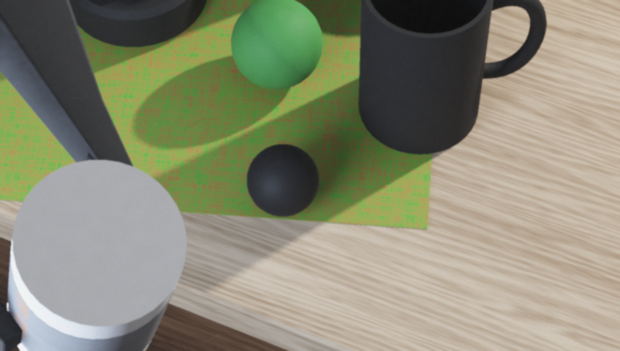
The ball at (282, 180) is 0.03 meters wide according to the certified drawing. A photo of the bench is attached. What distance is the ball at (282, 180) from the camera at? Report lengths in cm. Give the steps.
Real size = 3.0 cm (your figure)
Endpoints: (257, 155), (308, 205)
Apparent size = √((308 - 257)² + (205 - 155)²) = 71 px
Focal length ≈ 1600 px
Depth = focal length · real size / apparent size = 1600 · 3.0 / 71 = 67.6 cm
